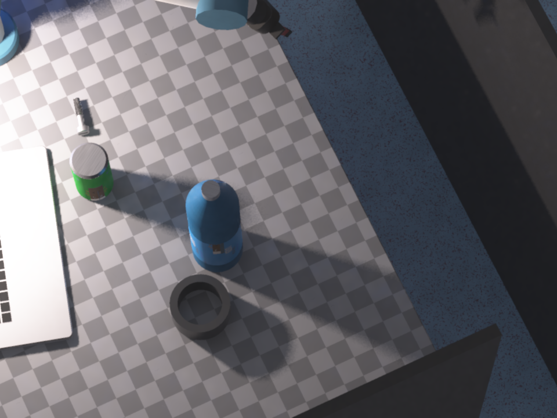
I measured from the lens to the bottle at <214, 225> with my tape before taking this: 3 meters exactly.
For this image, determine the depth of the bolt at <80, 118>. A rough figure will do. Roughly 3.2 meters.
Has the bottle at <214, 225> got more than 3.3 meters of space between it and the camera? No.
